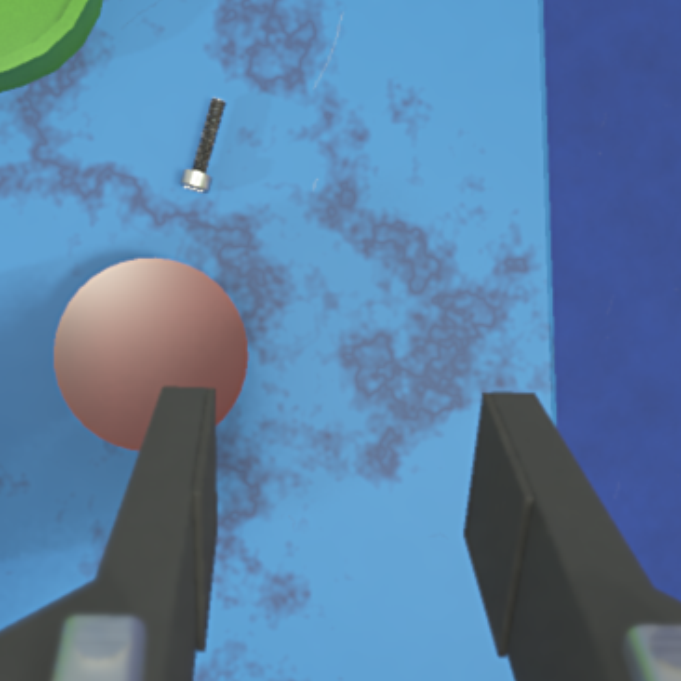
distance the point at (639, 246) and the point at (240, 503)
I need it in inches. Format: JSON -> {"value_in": 36.1}
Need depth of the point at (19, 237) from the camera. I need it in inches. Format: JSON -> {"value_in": 8.3}
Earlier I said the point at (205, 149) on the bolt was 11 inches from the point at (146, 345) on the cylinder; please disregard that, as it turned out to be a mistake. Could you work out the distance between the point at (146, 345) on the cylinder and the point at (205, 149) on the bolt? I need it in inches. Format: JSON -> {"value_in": 2}
